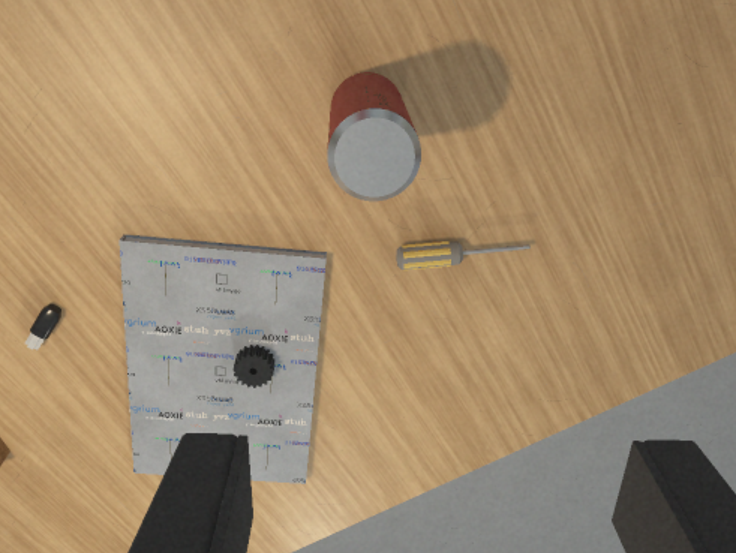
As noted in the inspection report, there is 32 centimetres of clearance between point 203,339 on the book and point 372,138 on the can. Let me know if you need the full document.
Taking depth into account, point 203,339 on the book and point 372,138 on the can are 32 centimetres apart.
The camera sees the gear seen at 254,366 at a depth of 65.7 centimetres.
